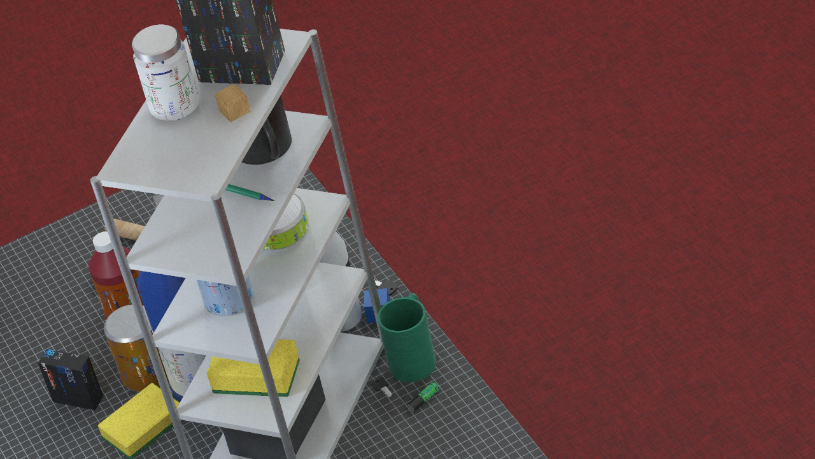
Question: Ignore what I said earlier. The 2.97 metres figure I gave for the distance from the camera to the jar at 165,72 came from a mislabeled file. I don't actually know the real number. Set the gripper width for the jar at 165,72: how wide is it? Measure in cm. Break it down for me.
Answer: Depth ≈ 273.7 cm
Edge pixels: (140, 80), (189, 65)
Size in pixels = √((189 - 140)² + (80 - 65)²) = 51 px
Focal length ≈ 2290 px
True size = depth · size in pixels / focal length = 273.7 · 51 / 2290 = 6.1 cm
